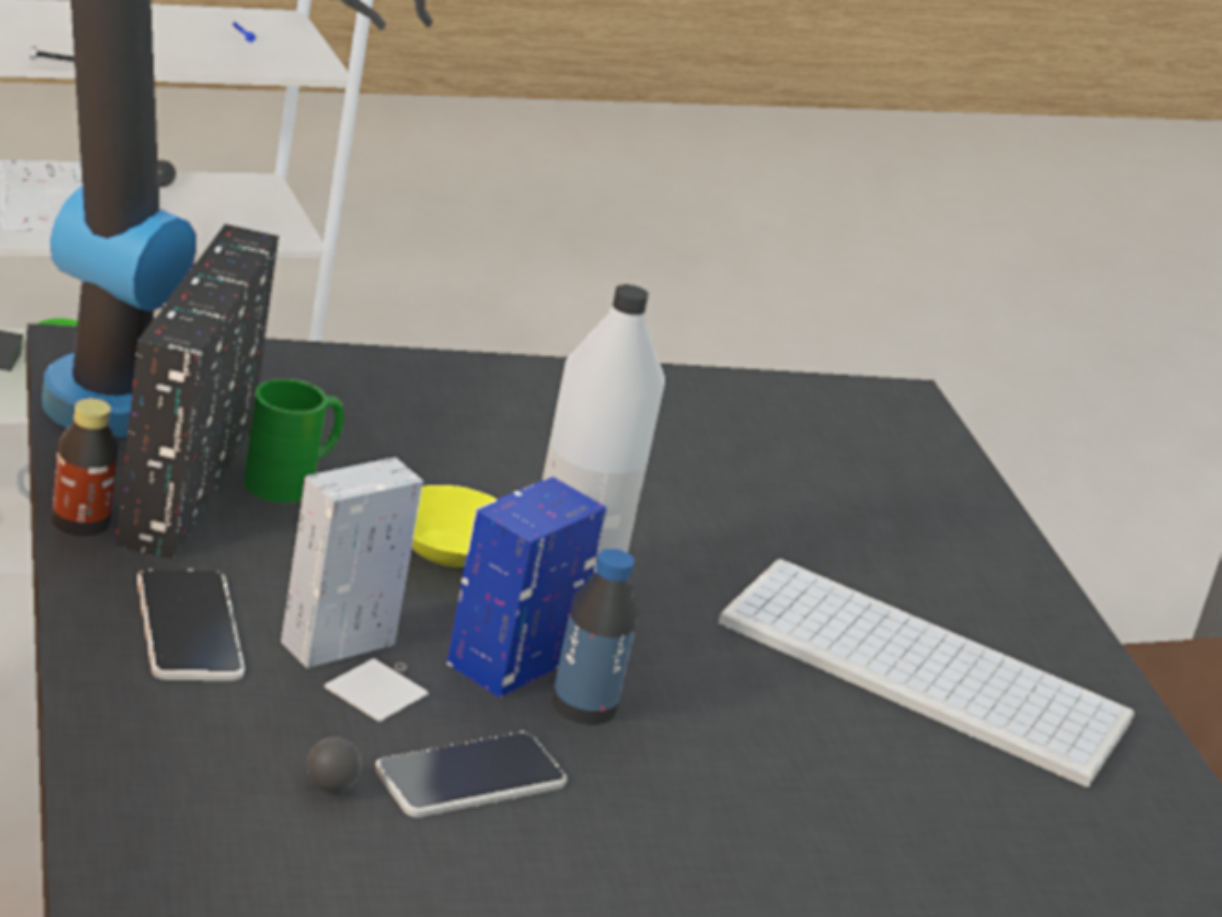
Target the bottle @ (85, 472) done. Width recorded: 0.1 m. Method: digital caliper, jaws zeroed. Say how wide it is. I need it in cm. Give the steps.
Actual size ~ 10.0 cm (your figure)
Answer: 10.0 cm
